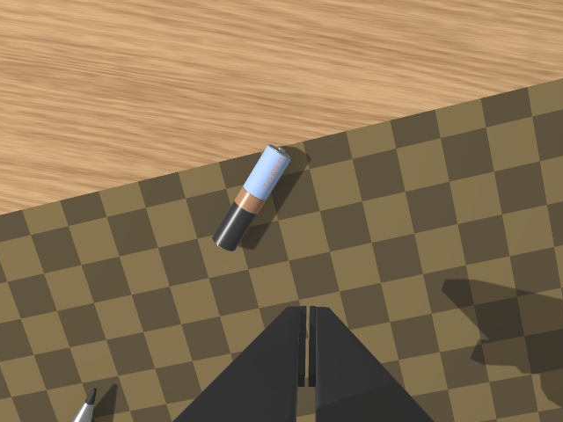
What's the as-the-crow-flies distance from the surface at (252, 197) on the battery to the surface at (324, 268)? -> about 0.042 m
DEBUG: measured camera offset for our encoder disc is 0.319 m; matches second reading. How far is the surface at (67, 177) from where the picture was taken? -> about 0.22 m
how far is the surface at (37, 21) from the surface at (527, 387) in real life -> about 0.246 m
